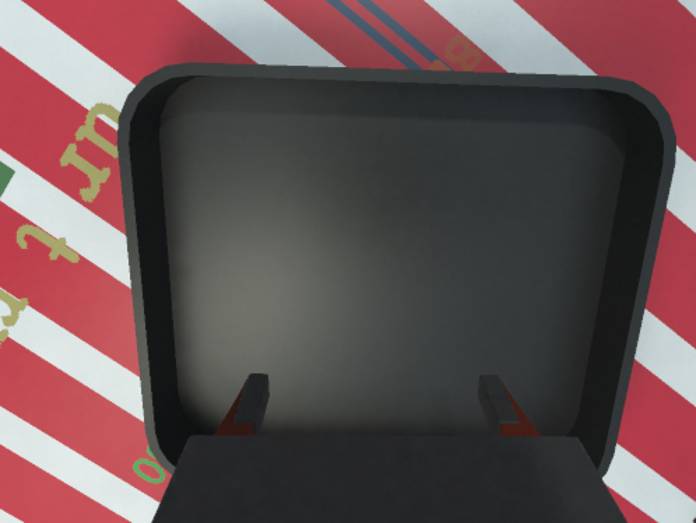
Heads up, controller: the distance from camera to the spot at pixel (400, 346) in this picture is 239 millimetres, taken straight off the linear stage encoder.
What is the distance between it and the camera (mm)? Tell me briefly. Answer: 239 millimetres.
